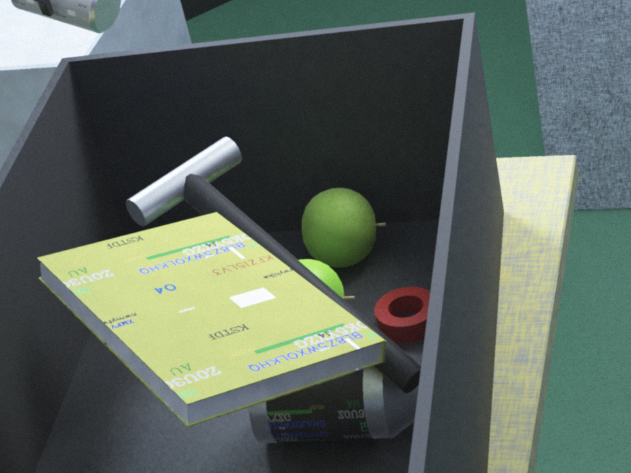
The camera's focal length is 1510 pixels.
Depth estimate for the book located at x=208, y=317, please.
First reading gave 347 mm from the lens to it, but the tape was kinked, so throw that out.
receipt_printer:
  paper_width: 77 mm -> 1127 mm
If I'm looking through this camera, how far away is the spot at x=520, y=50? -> 3483 mm
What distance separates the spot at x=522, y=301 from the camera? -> 1371 mm
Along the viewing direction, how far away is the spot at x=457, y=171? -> 1164 mm
